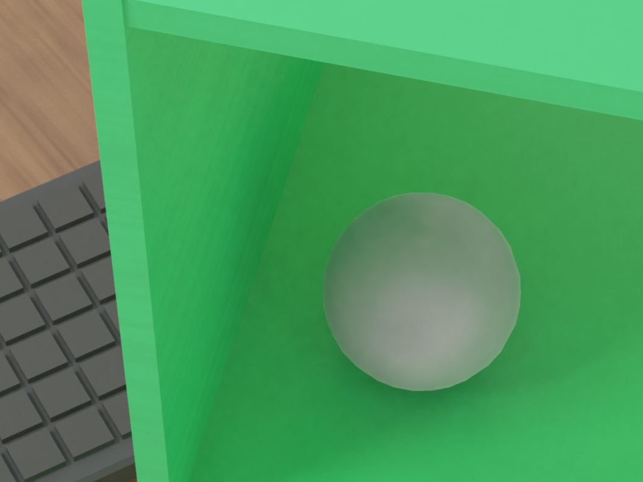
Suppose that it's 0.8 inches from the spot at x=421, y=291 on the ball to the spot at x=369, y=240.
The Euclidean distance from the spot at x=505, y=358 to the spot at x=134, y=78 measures 7.9 inches.
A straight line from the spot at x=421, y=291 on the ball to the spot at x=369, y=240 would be 0.8 inches long.
